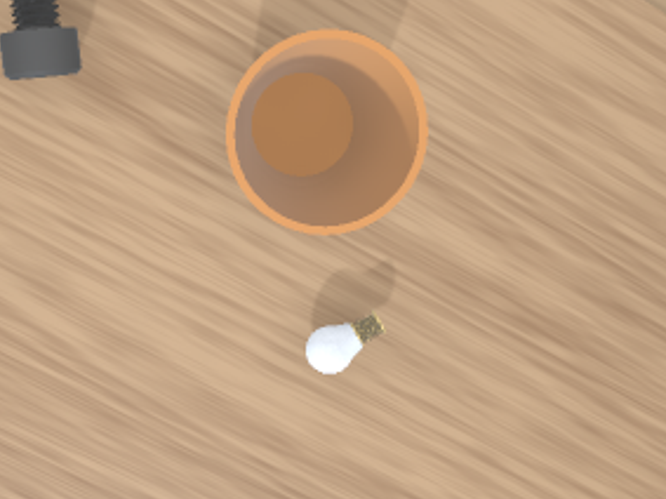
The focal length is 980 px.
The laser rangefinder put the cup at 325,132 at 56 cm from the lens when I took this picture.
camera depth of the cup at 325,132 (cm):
56
